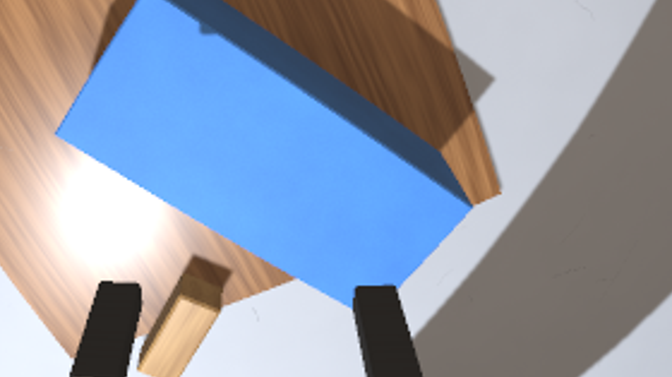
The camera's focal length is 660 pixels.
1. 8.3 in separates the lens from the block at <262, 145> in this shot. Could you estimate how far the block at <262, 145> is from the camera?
The depth is 8.3 in.
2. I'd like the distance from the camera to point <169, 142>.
The depth is 8.1 in.
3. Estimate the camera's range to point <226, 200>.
8.6 in.
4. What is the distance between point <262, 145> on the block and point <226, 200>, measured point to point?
0.9 in
